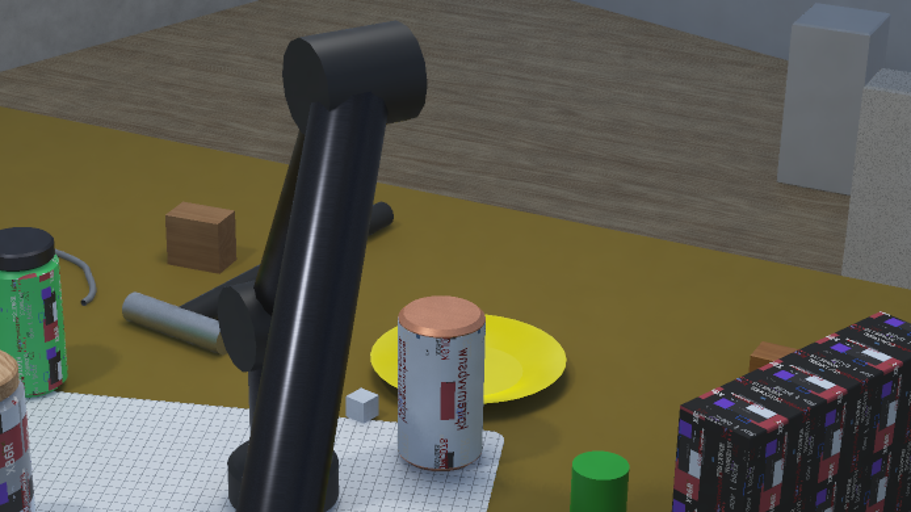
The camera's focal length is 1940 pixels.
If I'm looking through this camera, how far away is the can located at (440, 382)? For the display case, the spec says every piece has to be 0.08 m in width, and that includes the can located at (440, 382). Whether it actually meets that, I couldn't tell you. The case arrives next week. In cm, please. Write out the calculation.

True size: about 6.4 cm
Edges: (398, 383), (483, 383)
Size in the image = 483 - 398 = 85 px
Depth = focal length * true size / size in the image = 1940 * 6.4 / 85 = 146.1 cm
